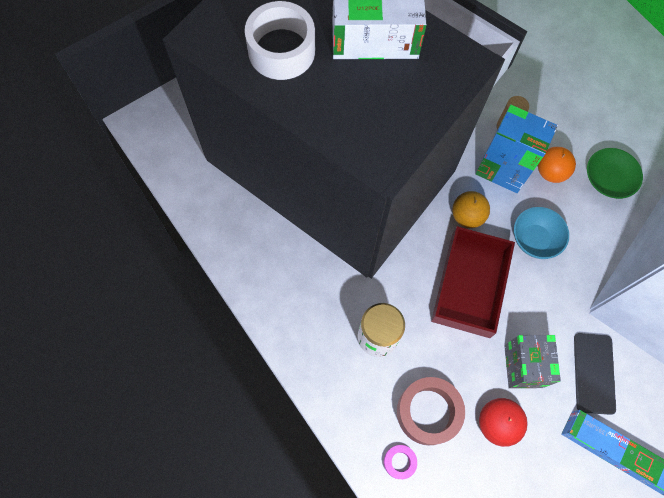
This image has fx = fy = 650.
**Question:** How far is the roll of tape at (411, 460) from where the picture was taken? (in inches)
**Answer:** Estimated at 43.2 in.

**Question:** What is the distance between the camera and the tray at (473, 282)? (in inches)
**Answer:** That's 48 in.

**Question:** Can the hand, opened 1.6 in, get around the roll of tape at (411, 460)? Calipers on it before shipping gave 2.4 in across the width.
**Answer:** no

